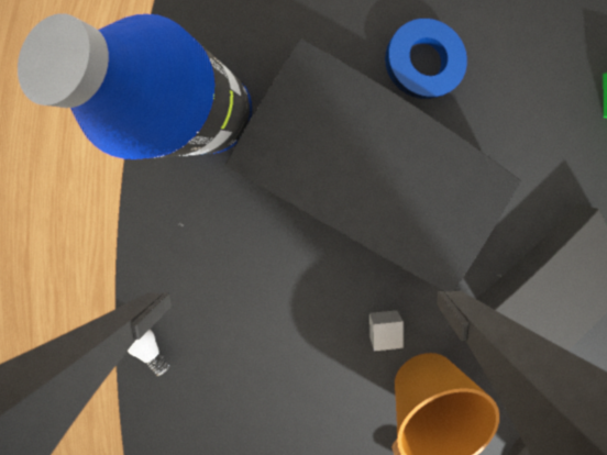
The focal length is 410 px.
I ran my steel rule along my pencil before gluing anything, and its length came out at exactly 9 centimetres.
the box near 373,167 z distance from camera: 28 centimetres.
